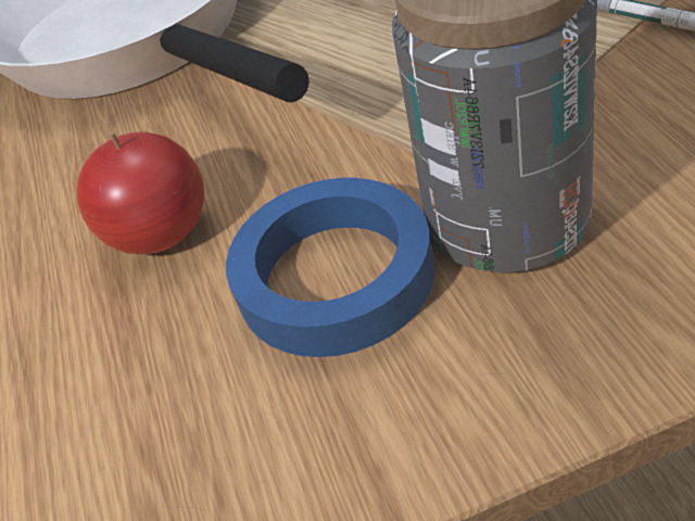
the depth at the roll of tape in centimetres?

38.3 cm.

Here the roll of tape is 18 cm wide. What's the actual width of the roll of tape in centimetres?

18 cm.

